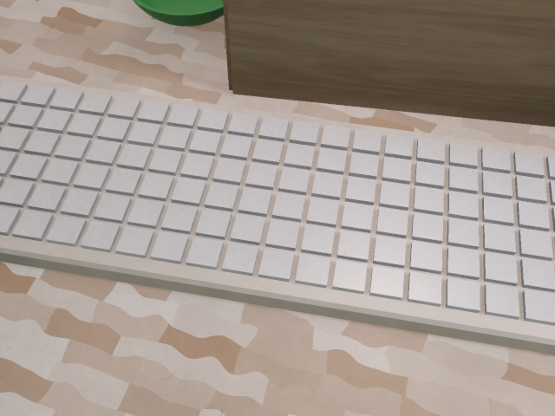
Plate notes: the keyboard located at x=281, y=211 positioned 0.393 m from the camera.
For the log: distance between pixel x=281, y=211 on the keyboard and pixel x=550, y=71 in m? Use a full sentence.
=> Taking depth into account, pixel x=281, y=211 on the keyboard and pixel x=550, y=71 are 0.214 m apart.
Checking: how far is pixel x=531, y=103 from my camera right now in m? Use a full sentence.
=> The range from the camera to pixel x=531, y=103 is 0.452 m.
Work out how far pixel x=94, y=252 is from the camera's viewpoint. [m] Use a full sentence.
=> The z-distance from the camera to pixel x=94, y=252 is 0.377 m.
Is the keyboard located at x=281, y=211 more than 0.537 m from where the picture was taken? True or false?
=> False
